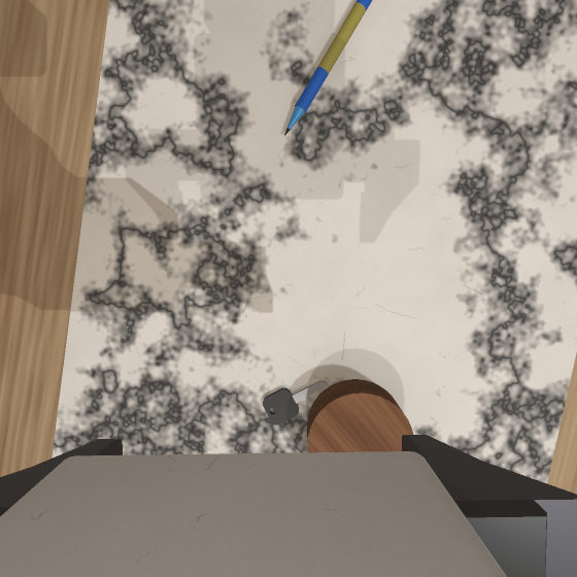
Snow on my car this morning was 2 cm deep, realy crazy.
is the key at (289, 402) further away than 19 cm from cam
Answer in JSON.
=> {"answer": true}
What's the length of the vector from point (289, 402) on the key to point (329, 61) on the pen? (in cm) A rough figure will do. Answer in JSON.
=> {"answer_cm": 20}
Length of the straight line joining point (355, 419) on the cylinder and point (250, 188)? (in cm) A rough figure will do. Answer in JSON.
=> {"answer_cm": 15}
